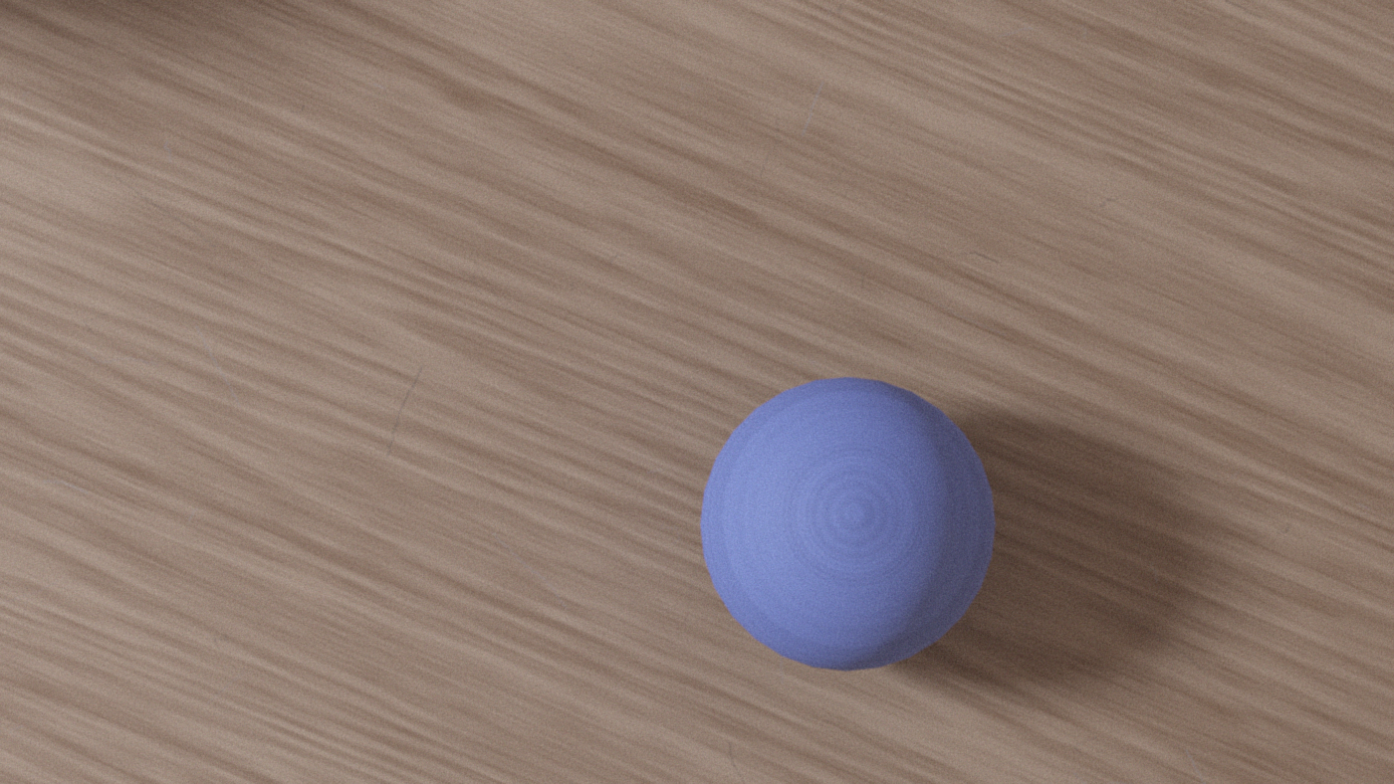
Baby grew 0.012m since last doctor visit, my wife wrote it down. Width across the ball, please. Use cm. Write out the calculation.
Distance from the camera ≈ 75.5 cm
Edges: (744, 421), (950, 627)
Span in pixels = sqrt((950 - 744)^2 + (627 - 421)^2) = 291 px
Focal length ≈ 4550 px
Physical span = distance from the camera * span in pixels / focal length = 75.5 * 291 / 4550 = 4.8 cm
